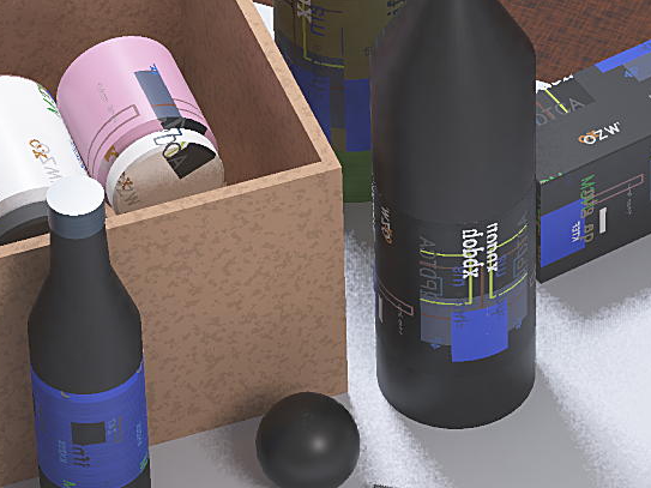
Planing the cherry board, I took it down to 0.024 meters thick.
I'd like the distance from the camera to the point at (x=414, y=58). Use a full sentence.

The distance from the camera to the point at (x=414, y=58) is 3.18 meters.

